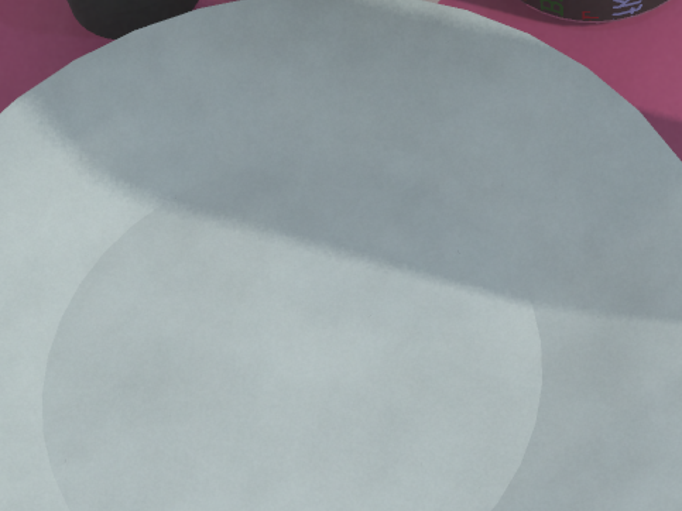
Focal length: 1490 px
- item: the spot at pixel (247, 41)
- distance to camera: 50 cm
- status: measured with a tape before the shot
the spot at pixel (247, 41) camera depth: 50 cm
